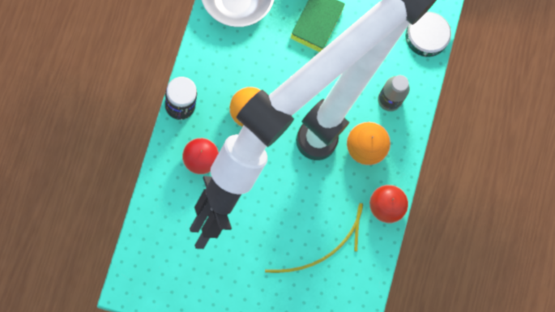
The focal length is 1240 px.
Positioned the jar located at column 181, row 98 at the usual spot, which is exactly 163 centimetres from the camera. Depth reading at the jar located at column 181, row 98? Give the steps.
Distance = 163.0 cm (from the question)
Answer: 163.0 cm
